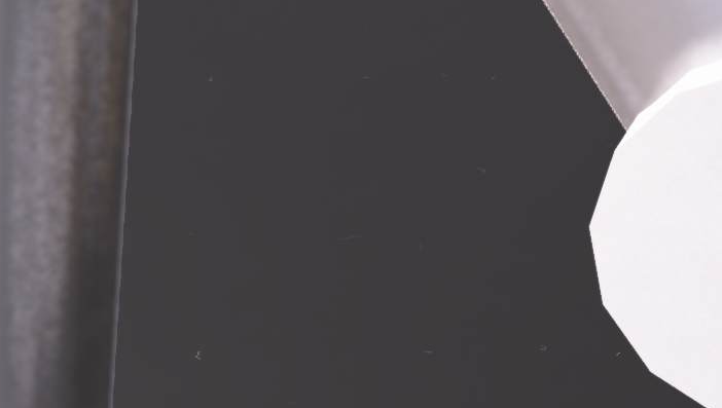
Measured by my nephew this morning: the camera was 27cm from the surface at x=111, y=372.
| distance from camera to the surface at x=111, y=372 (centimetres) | 27 |
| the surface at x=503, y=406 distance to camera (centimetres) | 53.1 |
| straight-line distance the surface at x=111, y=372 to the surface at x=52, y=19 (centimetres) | 8.3 |
